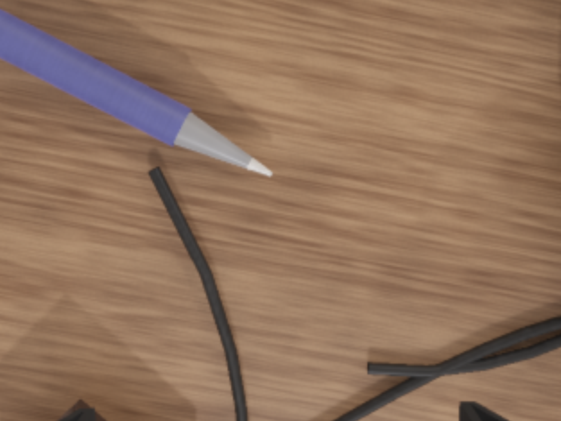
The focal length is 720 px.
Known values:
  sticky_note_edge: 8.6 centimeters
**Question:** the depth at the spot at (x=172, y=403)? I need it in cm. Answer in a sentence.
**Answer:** Along the camera's viewing axis, the spot at (x=172, y=403) is 27.5 centimeters out.

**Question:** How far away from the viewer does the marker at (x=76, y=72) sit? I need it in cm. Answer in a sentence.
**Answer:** The z-distance from the camera to the marker at (x=76, y=72) is 23.1 centimeters.

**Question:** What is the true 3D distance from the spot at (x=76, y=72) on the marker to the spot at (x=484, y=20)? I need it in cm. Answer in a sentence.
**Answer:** The spot at (x=76, y=72) on the marker and the spot at (x=484, y=20) are 13.7 centimeters apart.

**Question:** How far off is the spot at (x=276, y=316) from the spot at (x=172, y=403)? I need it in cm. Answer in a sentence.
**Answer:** The vector from the spot at (x=172, y=403) to the spot at (x=276, y=316) has a length of 5.3 centimeters.

